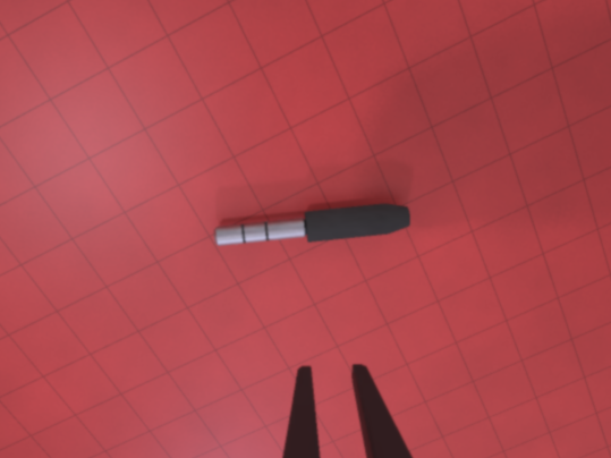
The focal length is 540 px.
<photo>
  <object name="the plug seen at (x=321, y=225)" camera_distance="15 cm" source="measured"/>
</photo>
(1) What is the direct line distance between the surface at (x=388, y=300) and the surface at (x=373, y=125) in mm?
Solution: 56
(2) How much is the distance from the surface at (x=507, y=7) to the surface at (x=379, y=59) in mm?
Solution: 35
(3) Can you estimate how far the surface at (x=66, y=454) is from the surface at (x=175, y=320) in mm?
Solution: 65
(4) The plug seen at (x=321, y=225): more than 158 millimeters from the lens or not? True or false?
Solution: False
